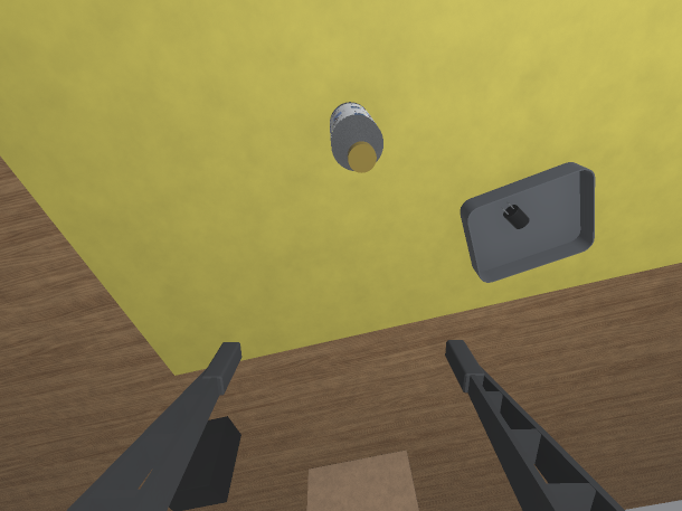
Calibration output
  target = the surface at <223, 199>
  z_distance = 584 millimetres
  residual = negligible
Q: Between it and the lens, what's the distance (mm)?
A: 584 millimetres
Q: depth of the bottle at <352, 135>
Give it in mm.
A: about 376 millimetres
